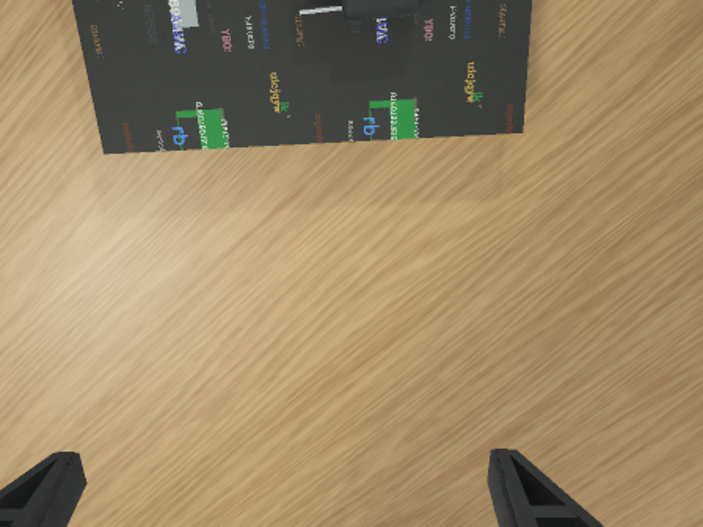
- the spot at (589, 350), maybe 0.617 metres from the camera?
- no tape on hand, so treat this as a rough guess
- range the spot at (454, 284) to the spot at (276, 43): 0.162 metres
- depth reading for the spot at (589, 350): 0.376 metres
